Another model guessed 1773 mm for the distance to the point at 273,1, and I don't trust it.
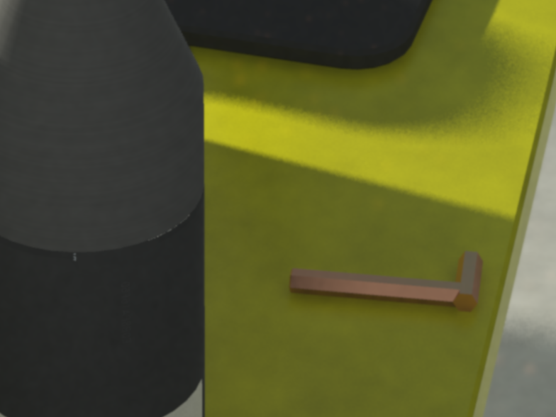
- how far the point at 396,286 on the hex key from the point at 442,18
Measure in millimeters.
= 214
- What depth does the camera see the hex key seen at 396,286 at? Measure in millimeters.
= 1147
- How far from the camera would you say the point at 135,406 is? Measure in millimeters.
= 953
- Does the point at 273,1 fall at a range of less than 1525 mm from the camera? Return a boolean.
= True
